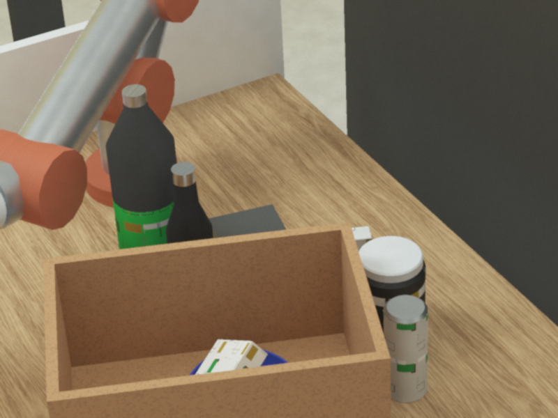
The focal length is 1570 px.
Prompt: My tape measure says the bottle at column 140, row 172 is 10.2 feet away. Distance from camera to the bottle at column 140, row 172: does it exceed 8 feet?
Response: yes

